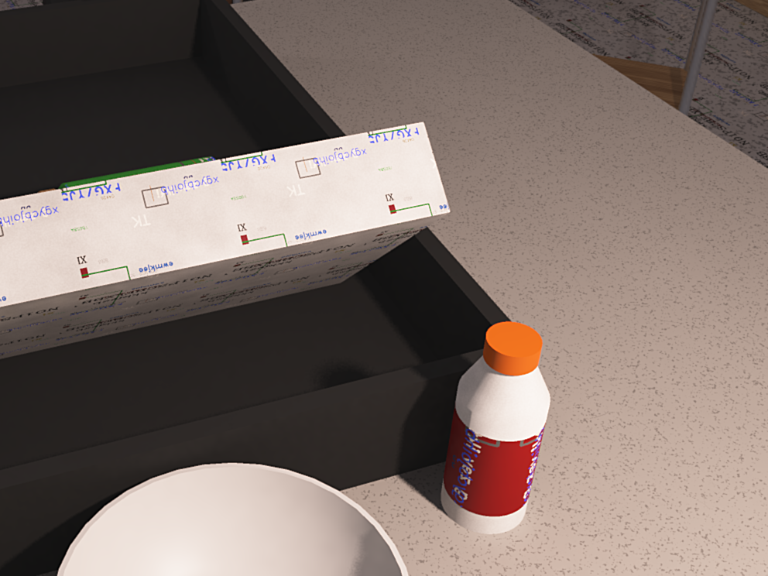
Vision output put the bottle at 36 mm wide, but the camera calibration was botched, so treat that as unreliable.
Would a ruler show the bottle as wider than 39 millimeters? yep
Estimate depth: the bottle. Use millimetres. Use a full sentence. The range from the camera to the bottle is 635 millimeters.
